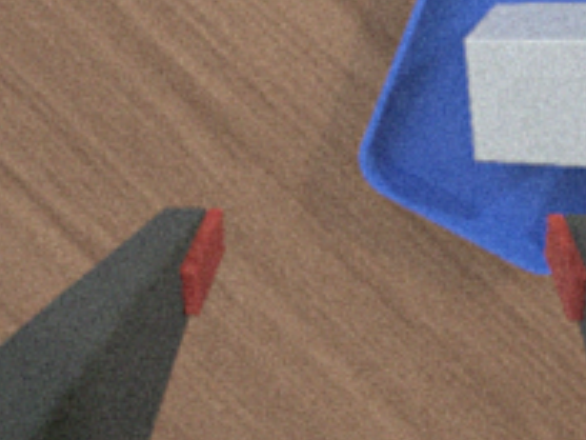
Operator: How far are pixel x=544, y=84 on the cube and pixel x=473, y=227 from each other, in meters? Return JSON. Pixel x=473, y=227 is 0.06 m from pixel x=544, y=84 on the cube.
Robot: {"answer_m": 0.06}
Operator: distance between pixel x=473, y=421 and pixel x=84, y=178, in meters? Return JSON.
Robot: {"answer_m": 0.16}
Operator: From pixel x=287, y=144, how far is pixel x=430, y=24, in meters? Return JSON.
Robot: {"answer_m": 0.06}
